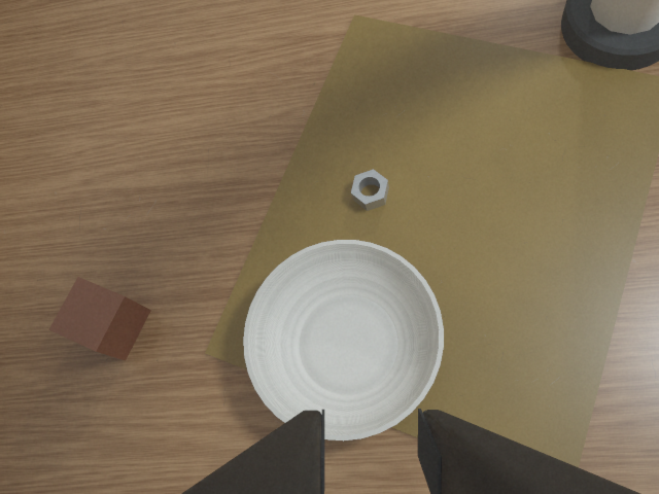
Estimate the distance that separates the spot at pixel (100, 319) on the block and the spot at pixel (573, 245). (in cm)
approximately 34 centimetres

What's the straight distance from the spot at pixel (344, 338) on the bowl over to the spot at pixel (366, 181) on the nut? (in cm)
approximately 12 centimetres

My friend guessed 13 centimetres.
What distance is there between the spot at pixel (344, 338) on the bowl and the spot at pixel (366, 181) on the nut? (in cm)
approximately 12 centimetres

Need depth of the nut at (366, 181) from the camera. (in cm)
approximately 46 centimetres

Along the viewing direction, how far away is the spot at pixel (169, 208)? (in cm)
approximately 49 centimetres

